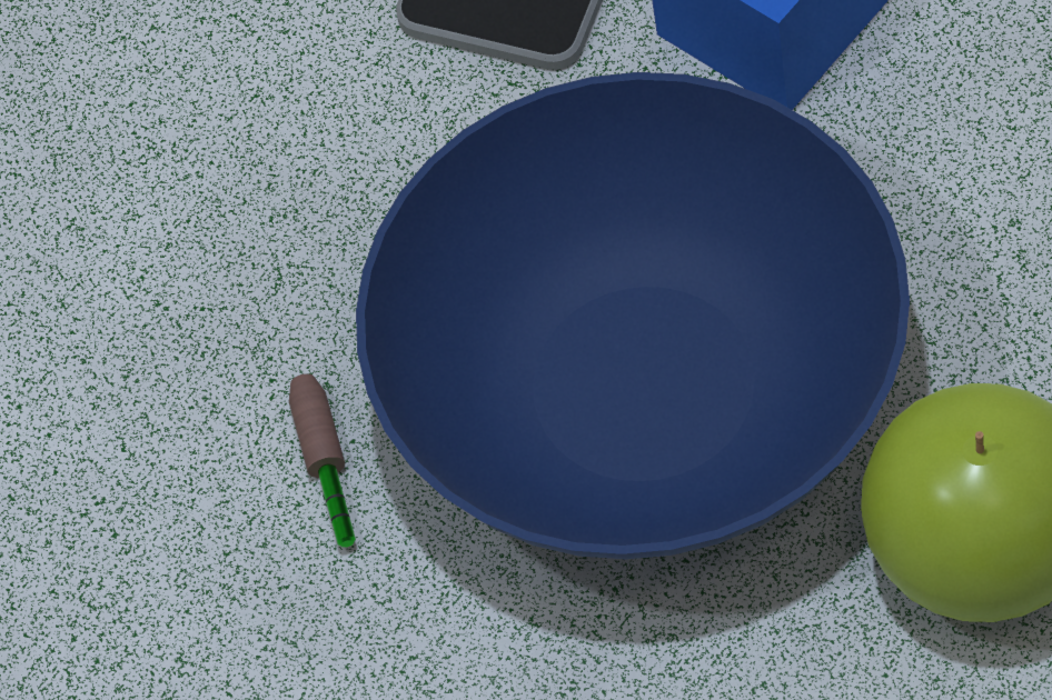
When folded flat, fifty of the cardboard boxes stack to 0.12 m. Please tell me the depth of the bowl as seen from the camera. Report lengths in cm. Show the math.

Actual span ≈ 17.9 cm
Endpoints: (356, 315), (907, 315)
Span in the image = 907 − 356 = 551 px
Focal length ≈ 4630 px
Depth = focal length × actual span / span in the image = 4630 × 17.9 / 551 = 150.4 cm
